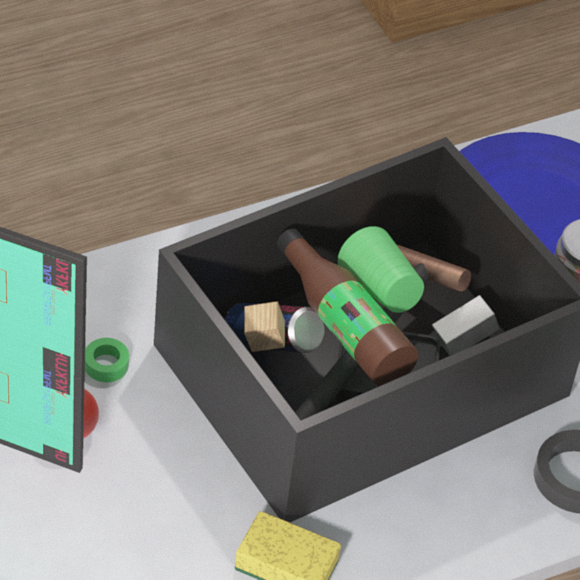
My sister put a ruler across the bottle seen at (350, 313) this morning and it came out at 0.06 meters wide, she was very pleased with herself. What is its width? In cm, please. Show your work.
True size ≈ 6.0 cm (from the question)
There's nothing to calculate: the width is 6.0 cm.
